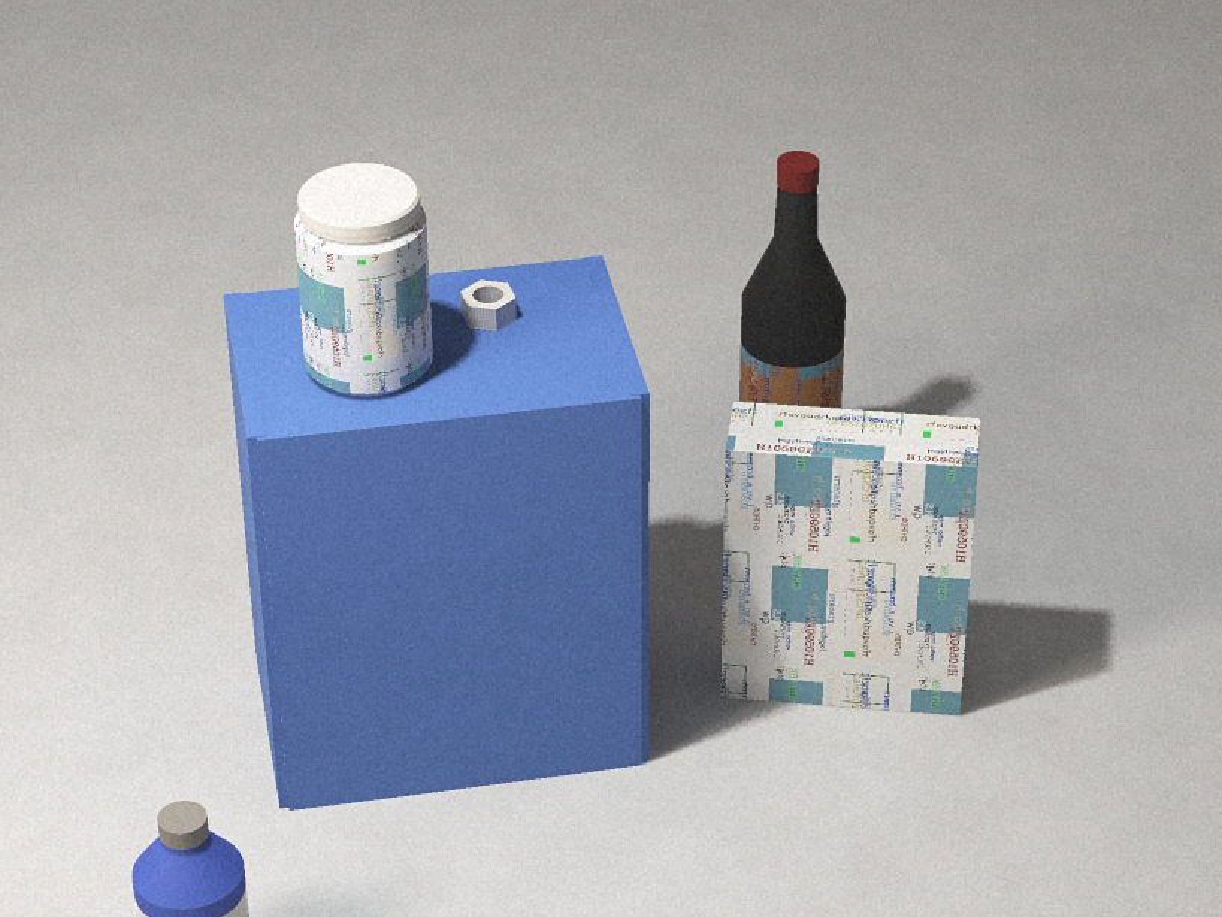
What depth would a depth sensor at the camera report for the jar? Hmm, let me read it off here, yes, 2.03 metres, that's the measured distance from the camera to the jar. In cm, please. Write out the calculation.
Depth ≈ 203.0 cm (as stated)
Answer: 203.0 cm
